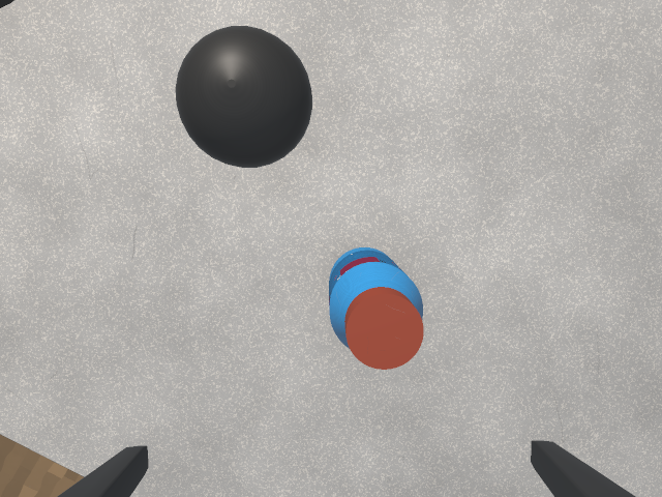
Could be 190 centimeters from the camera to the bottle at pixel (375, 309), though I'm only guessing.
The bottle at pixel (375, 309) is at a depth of 17 centimeters.
